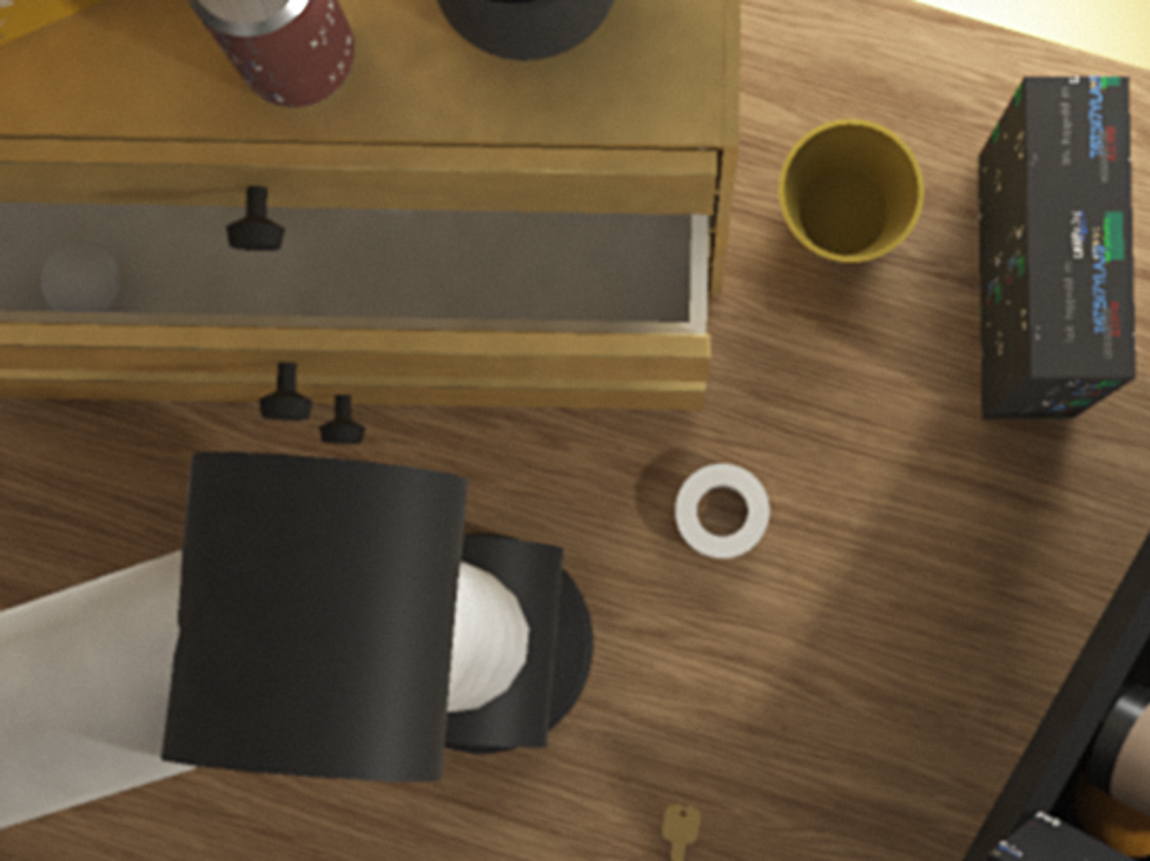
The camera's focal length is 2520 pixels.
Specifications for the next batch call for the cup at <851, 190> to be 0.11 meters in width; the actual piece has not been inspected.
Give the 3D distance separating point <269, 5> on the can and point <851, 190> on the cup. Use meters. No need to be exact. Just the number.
0.63
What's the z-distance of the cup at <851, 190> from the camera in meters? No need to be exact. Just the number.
1.56
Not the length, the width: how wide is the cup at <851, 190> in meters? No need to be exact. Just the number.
0.09
